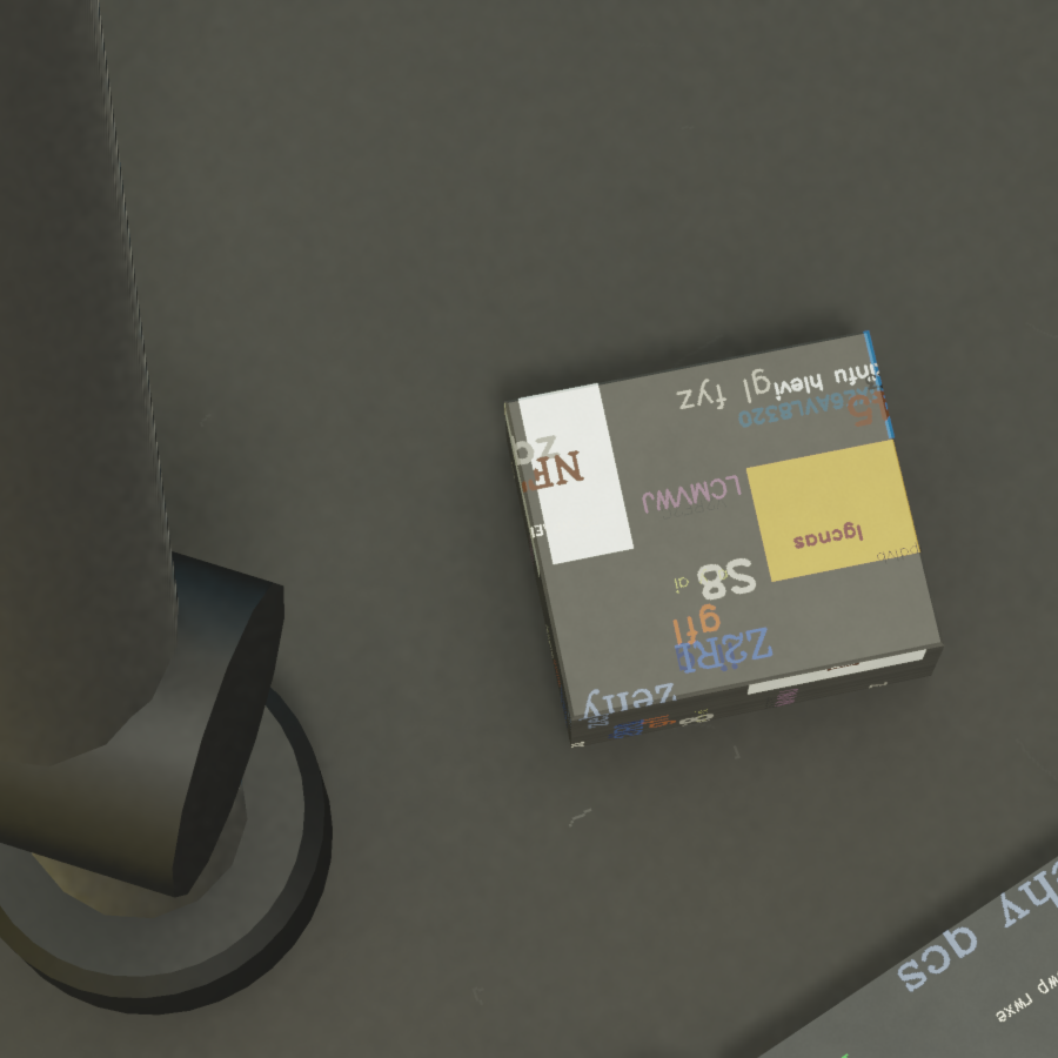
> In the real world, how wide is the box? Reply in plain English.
Maybe 8.4 cm.
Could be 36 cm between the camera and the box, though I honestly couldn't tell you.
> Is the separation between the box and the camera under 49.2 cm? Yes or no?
No
